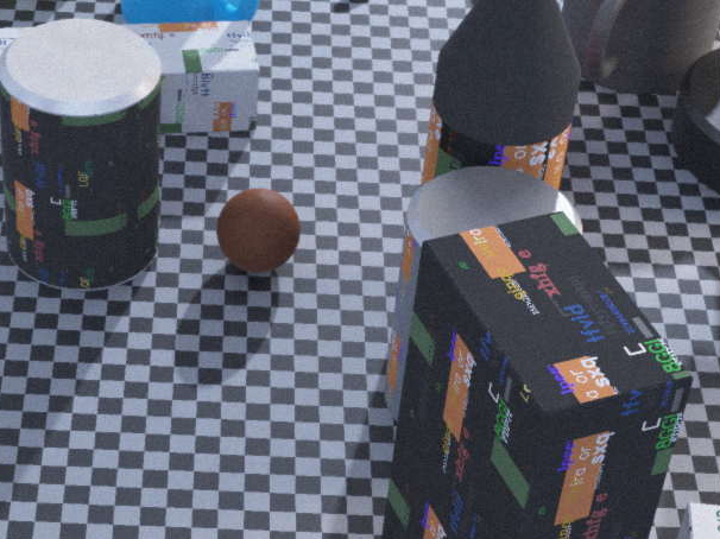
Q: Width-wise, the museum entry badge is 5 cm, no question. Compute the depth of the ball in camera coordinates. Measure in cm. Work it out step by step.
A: Actual size ≈ 4.0 cm
Edges: (229, 259), (287, 200)
Size in the image = √((287 - 229)² + (259 - 200)²) = 83 px
Focal length ≈ 1980 px
Depth = focal length · actual size / size in the image = 1980 · 4.0 / 83 = 95.4 cm
